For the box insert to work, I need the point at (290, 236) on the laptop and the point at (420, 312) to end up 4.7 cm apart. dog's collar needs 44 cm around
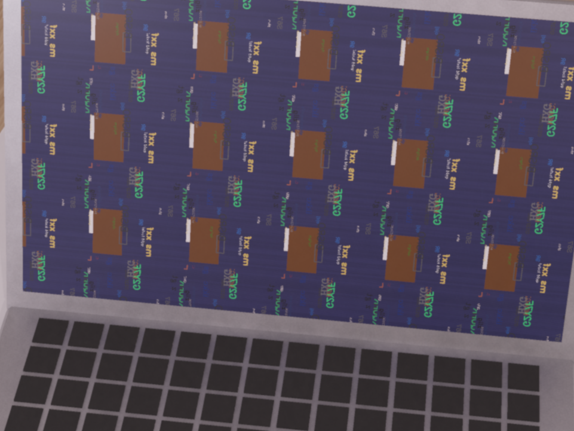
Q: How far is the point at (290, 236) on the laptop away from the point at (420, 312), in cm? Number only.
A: 7.8
